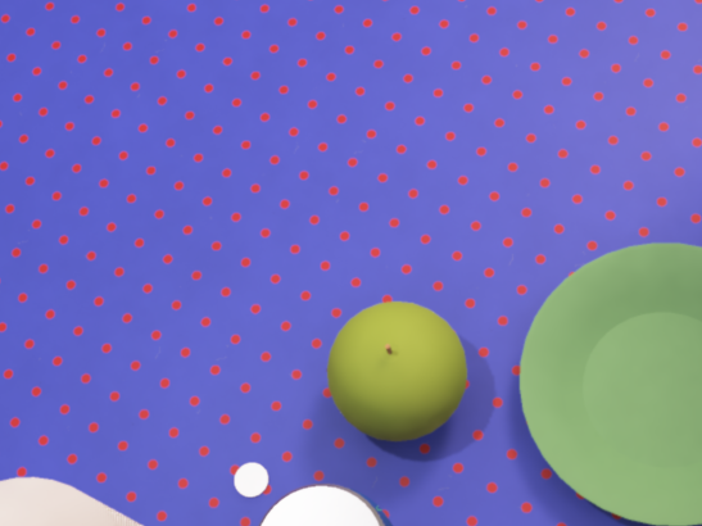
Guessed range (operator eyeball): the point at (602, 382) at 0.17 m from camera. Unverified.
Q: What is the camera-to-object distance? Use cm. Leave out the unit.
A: 68.2
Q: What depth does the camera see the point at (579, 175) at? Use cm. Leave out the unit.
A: 73.4
